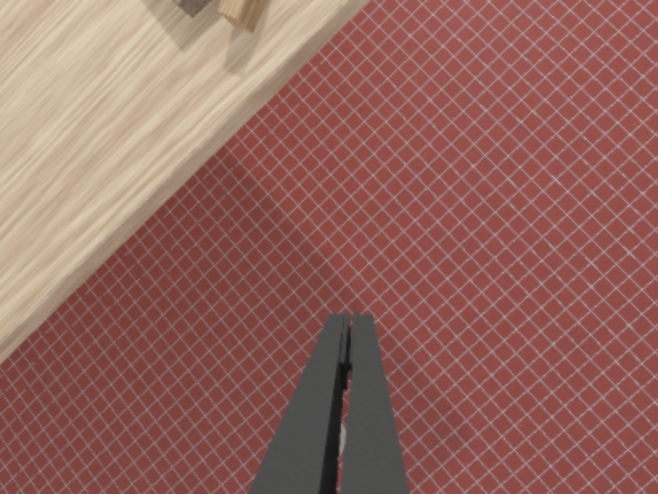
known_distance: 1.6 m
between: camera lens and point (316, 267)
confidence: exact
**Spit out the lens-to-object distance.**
1.6 m.

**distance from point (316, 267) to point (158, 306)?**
0.634 m.

